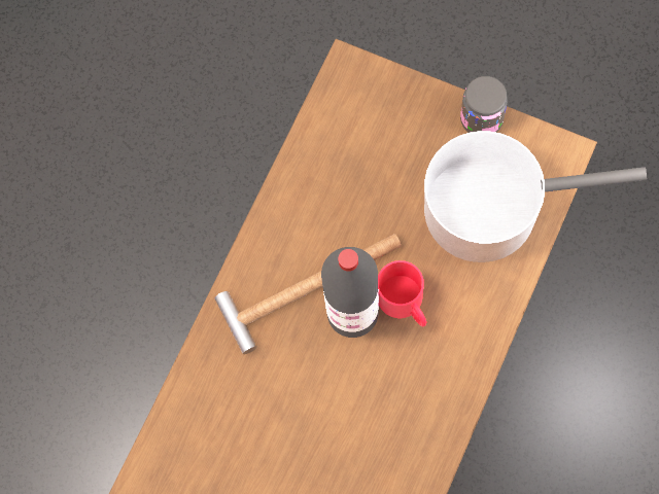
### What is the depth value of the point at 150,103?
3.22 meters

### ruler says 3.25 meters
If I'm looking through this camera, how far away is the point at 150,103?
3.25 meters

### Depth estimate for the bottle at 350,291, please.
2.11 meters

